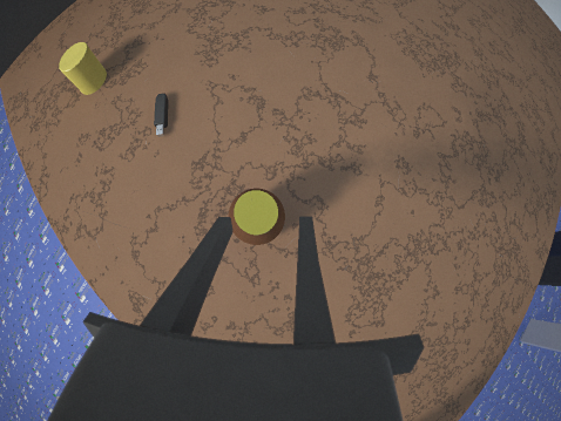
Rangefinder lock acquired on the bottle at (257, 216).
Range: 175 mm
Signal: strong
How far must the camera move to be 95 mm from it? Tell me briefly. Going by the figure you gave, it's 80 mm.
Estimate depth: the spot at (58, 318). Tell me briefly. Measured from the camera, the spot at (58, 318) is 976 mm away.
